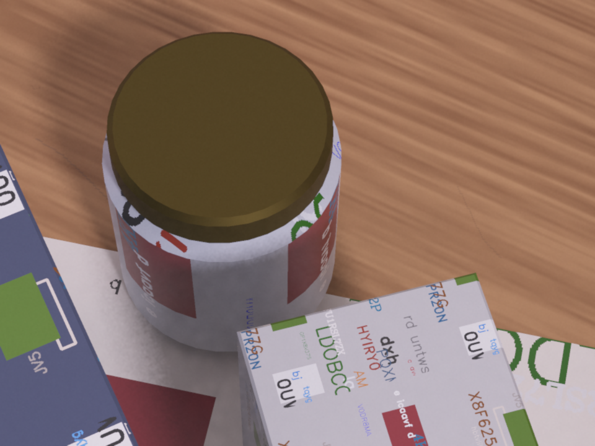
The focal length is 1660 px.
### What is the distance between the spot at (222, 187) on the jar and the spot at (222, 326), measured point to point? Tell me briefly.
roughly 71 millimetres

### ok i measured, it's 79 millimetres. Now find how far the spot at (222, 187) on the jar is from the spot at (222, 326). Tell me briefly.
Based on your figure, 79 millimetres.

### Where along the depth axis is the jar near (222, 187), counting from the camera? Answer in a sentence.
It's 560 millimetres away.

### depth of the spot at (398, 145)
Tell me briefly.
694 millimetres from the camera.

